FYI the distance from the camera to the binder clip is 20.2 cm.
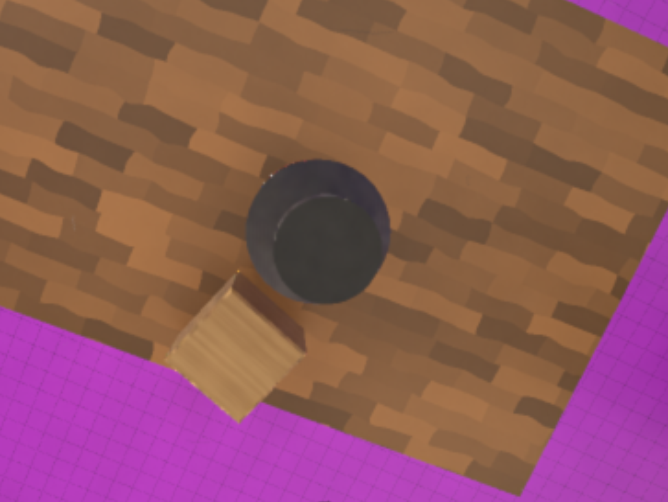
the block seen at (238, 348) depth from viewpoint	26.7 cm
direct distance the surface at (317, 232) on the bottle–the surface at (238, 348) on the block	11.9 cm
